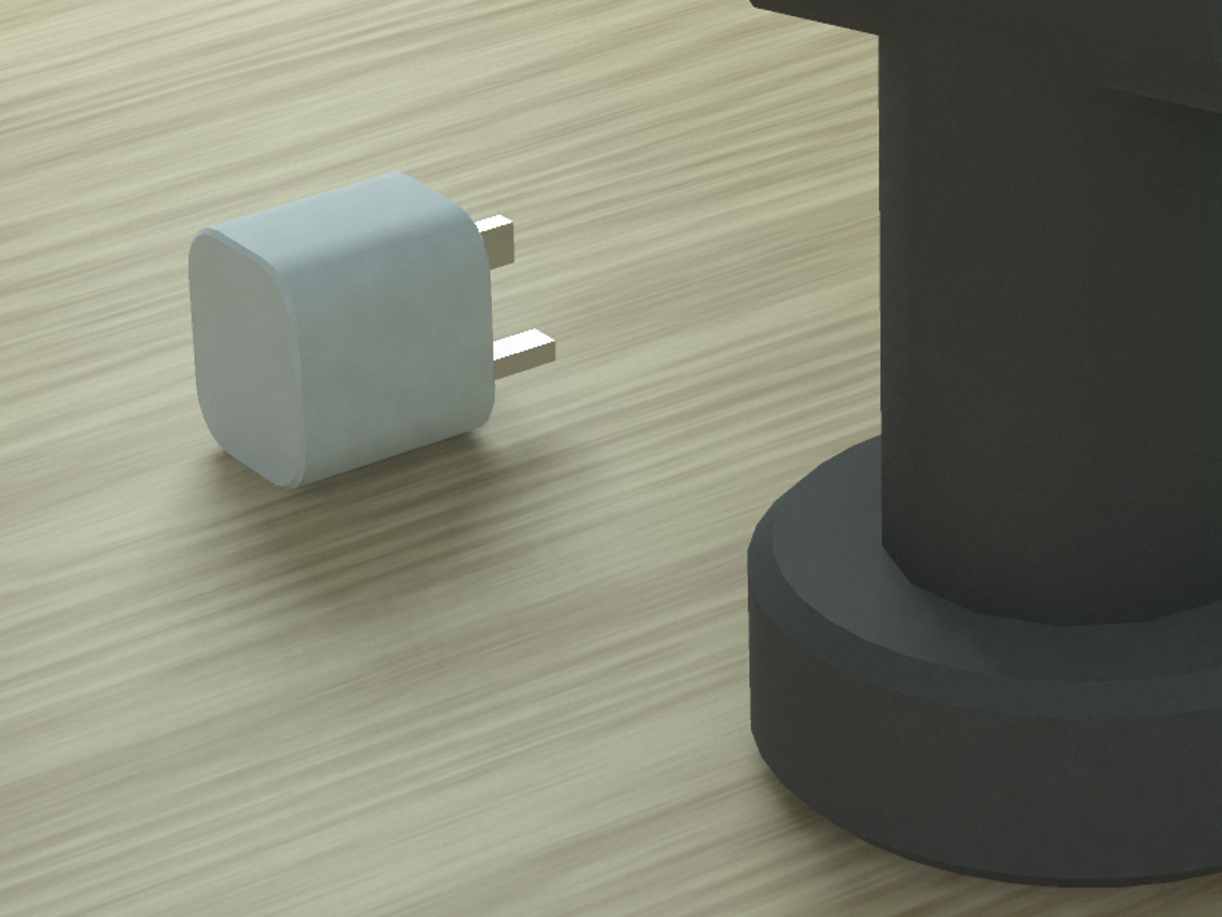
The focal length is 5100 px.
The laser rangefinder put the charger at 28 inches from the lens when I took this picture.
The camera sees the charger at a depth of 28 inches.
